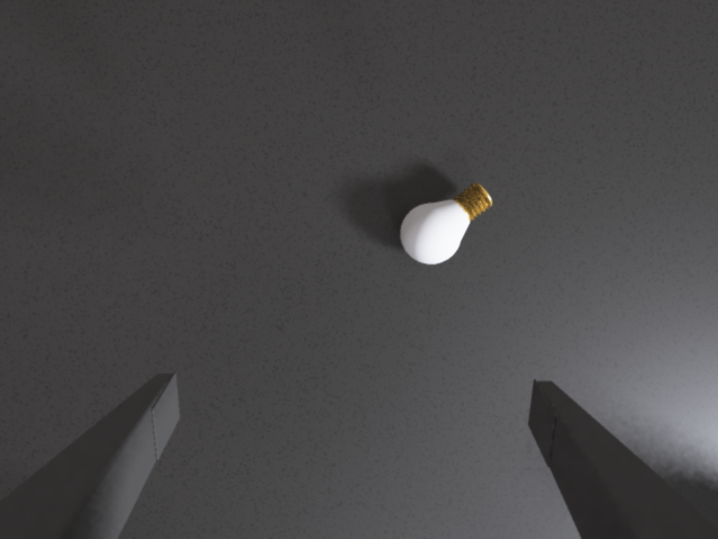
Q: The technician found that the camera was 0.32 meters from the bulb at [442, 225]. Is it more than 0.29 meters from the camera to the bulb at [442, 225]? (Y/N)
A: Y
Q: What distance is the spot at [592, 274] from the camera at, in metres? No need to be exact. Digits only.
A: 0.36
